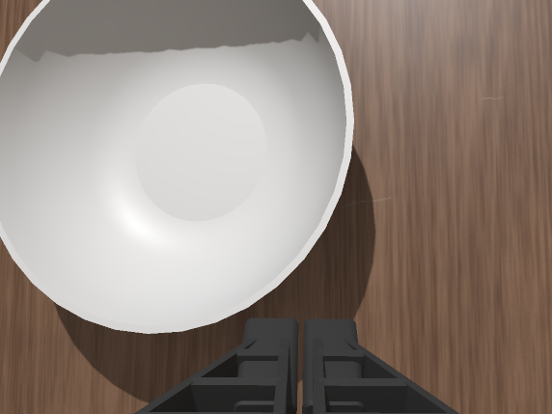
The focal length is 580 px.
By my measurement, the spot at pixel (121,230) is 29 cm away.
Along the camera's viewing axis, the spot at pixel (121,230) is 29 cm out.
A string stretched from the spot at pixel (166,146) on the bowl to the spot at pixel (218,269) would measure 7.2 cm.
